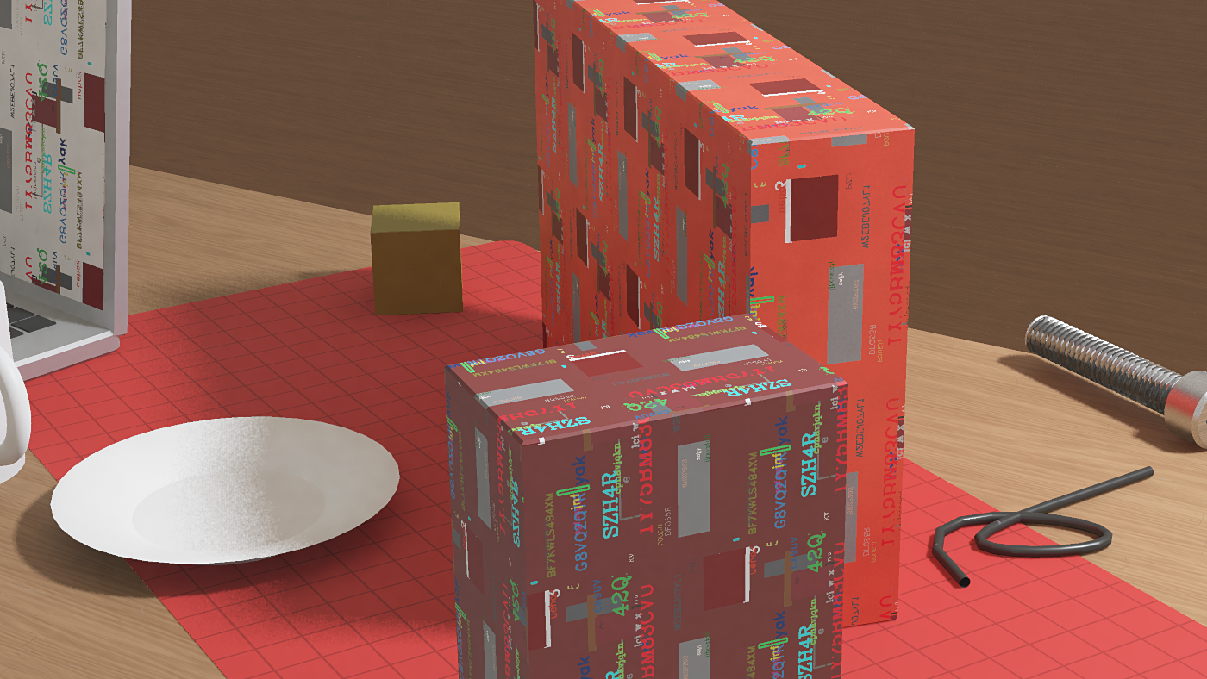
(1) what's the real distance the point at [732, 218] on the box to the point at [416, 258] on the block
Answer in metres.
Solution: approx. 0.387 metres
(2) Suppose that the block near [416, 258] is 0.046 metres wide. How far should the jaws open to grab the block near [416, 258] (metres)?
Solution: 0.046 metres
